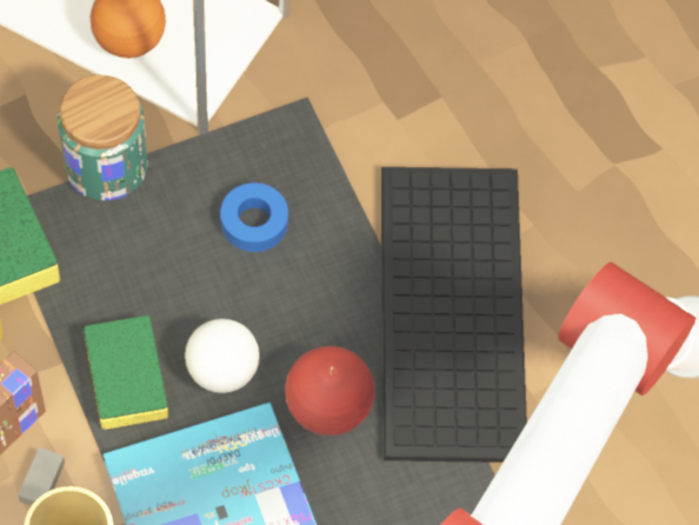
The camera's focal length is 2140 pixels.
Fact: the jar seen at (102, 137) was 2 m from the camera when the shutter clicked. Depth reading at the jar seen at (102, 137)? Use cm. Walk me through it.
Distance from the camera ≈ 200.0 cm (your figure)
There's nothing to calculate: the depth is 200.0 cm.
